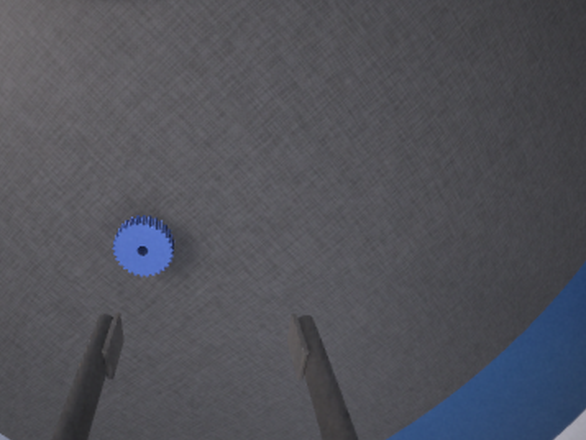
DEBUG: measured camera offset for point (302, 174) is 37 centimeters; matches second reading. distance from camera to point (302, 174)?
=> 37 centimeters
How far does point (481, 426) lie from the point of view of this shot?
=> 264.9 centimeters
